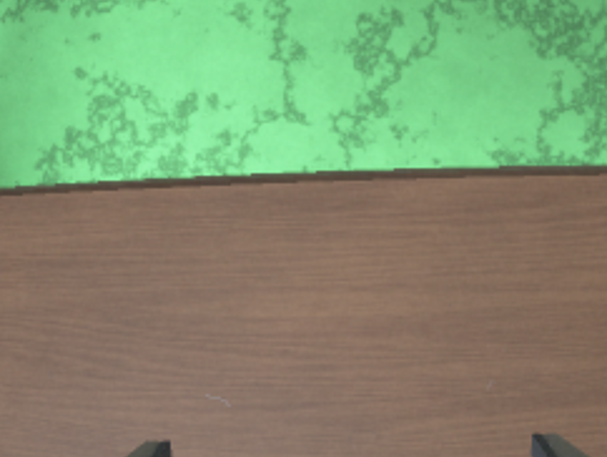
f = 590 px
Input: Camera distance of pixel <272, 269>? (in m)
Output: 0.202 meters
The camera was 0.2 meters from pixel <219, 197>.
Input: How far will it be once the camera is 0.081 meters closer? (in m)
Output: 0.119 meters
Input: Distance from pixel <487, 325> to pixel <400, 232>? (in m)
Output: 0.045 meters
